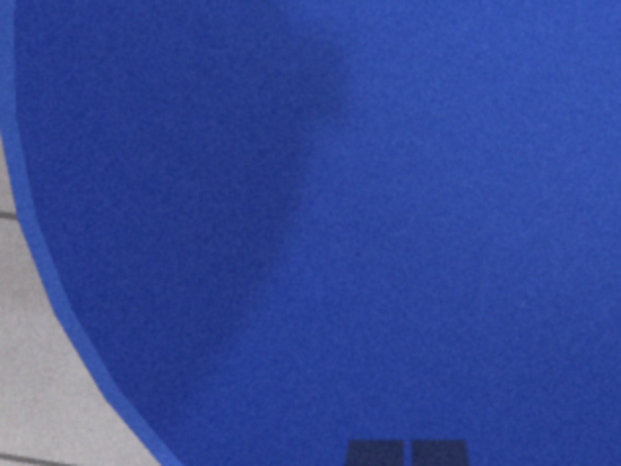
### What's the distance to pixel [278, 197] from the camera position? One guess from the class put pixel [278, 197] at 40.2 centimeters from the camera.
approx. 19.2 centimeters

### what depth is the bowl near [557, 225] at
approx. 19 centimeters

